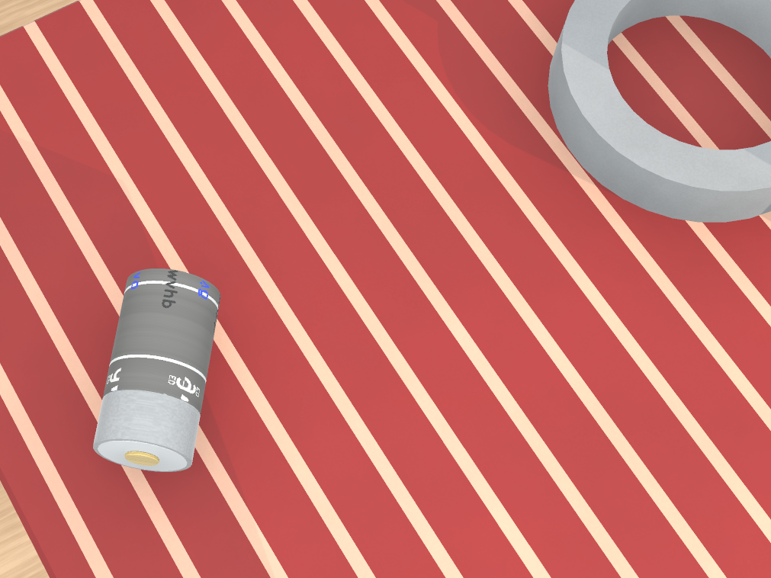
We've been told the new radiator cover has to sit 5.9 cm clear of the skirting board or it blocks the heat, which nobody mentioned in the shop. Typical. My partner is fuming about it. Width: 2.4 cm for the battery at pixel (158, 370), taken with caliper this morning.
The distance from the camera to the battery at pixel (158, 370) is 32.1 cm.
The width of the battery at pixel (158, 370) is 2.4 cm.
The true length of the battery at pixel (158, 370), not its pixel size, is 5 cm.
